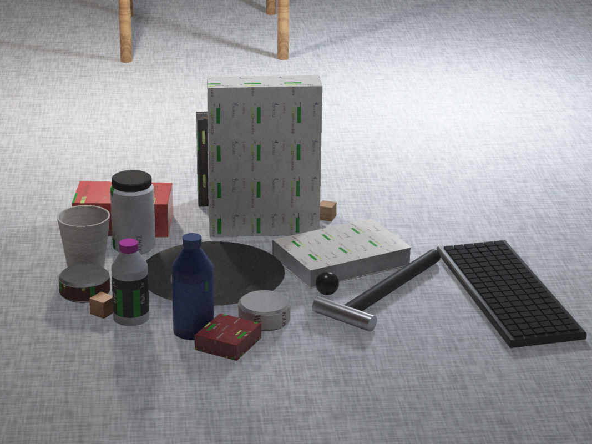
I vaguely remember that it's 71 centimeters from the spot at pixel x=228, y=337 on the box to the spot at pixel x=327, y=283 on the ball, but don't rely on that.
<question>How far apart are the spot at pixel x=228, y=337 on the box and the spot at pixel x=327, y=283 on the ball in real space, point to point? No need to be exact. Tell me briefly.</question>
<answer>My estimate is 24 centimeters.</answer>
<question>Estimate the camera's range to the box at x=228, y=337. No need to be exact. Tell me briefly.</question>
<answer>Its depth is about 237 centimeters.</answer>
